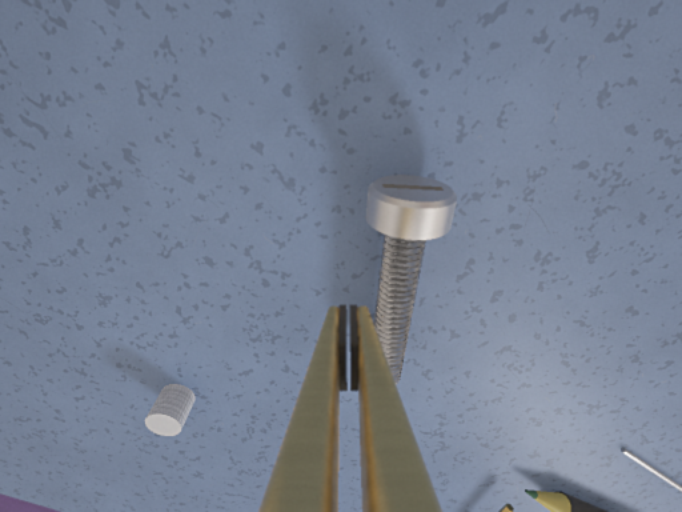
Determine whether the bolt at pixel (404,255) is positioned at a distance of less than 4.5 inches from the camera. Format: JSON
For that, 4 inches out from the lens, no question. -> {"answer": true}
